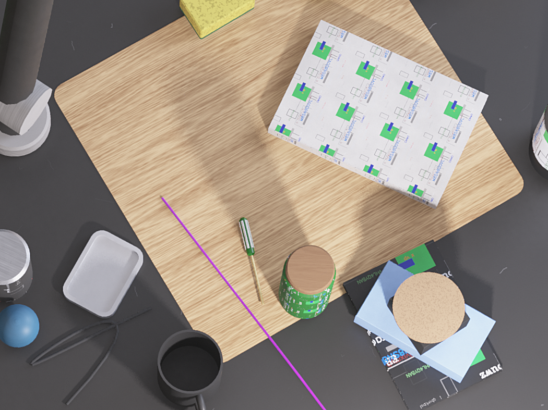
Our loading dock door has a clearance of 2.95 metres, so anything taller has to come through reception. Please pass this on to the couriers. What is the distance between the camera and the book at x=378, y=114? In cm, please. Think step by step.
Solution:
Physical size ≈ 24.7 cm
Endpoints: (293, 75), (461, 152)
Apparent size = √((461 - 293)² + (152 - 75)²) = 185 px
Focal length ≈ 2920 px
Depth = focal length · physical size / apparent size = 2920 · 24.7 / 185 = 389.9 cm
